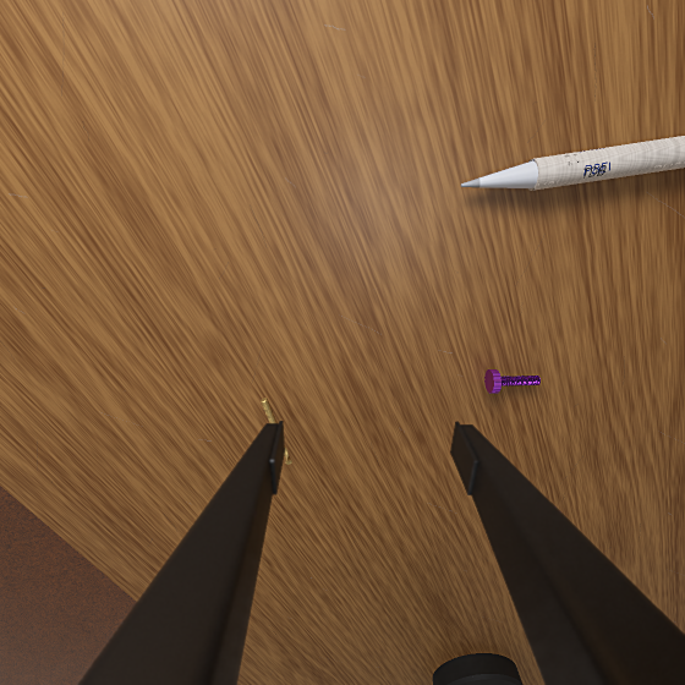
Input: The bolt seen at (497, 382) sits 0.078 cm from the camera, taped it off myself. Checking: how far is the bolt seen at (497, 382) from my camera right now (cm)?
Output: Roughly 22.1 cm. The 0.078 cm figure must have the wrong number or unit.
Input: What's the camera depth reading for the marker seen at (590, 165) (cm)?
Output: approx. 16.9 cm
